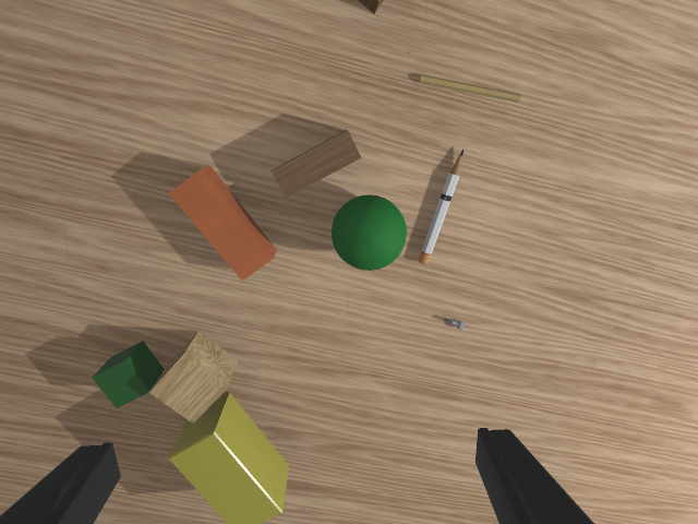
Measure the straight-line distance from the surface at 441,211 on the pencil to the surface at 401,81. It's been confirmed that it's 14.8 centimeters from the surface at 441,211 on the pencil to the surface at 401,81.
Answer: 14.8 centimeters.
